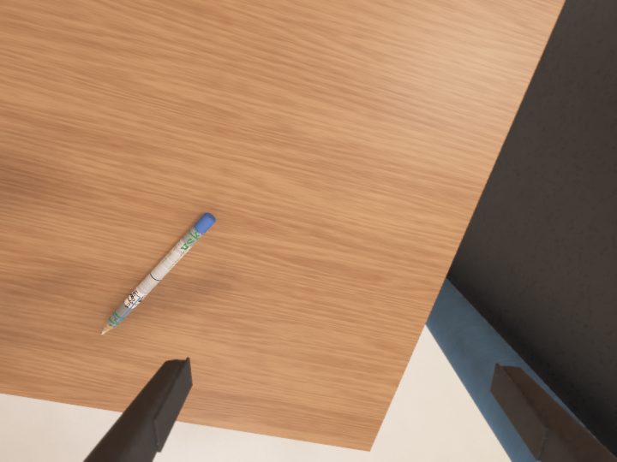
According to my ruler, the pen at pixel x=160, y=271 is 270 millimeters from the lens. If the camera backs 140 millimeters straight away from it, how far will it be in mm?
410 millimeters
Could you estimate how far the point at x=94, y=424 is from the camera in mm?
1192 millimeters
